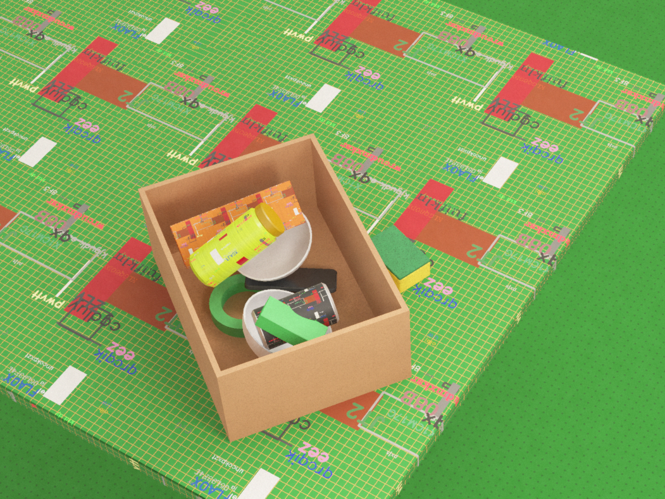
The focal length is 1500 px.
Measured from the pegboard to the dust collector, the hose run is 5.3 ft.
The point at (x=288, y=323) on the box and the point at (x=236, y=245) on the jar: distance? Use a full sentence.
The point at (x=288, y=323) on the box and the point at (x=236, y=245) on the jar are 0.5 ft apart.

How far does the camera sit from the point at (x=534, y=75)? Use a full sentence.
The camera is separated from the point at (x=534, y=75) by 9.1 ft.

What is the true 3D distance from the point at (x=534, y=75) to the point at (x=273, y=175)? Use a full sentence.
Measured in 3D, the distance from the point at (x=534, y=75) to the point at (x=273, y=175) is 1.9 ft.

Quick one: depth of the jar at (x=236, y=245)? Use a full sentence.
The camera depth at the jar at (x=236, y=245) is 7.5 ft.

